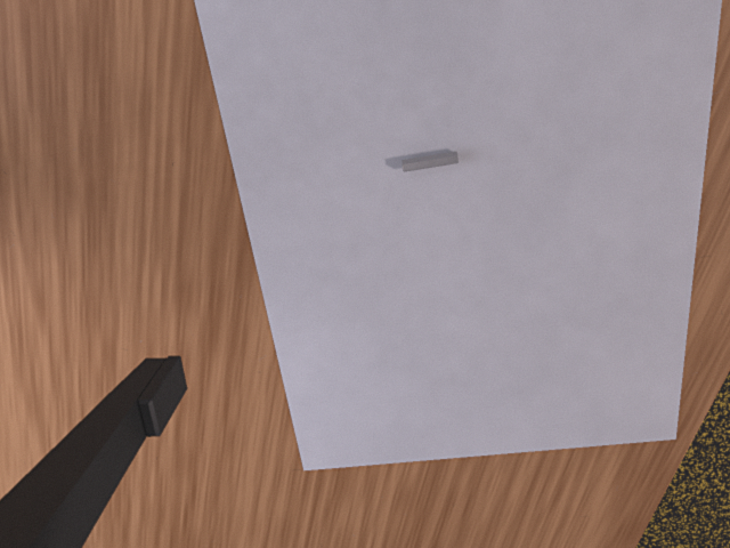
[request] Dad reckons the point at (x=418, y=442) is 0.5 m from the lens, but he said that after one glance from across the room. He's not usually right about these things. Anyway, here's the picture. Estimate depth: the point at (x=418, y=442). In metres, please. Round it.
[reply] 0.44
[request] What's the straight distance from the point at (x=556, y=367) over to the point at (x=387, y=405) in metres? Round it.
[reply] 0.12
